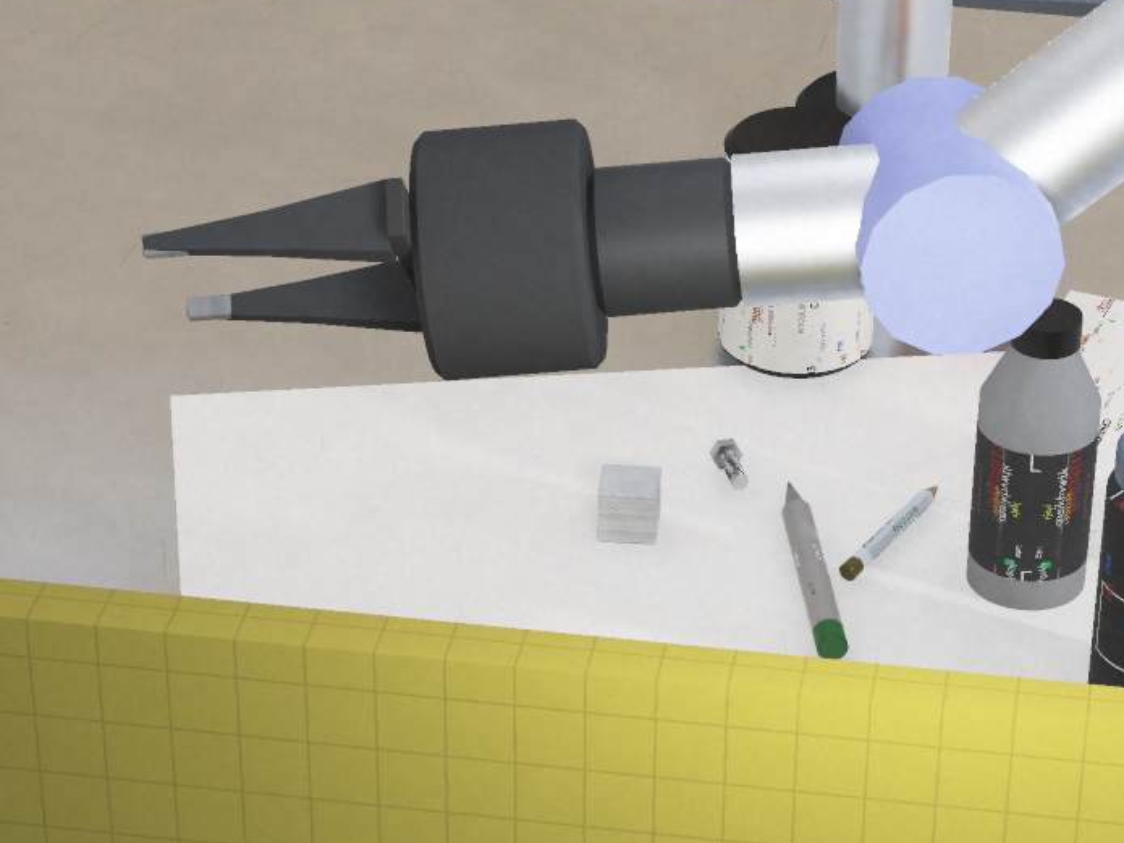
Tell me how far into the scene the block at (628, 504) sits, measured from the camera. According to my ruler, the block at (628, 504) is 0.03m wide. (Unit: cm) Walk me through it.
True span: about 3.0 cm (your figure)
Edge pixels: (597, 502), (658, 505)
Apparent span = sqrt((658 - 597)^2 + (505 - 502)^2) = 61 px
Focal length: about 3720 px
Distance = focal length * true span / apparent span = 3720 * 3.0 / 61 = 183.0 cm
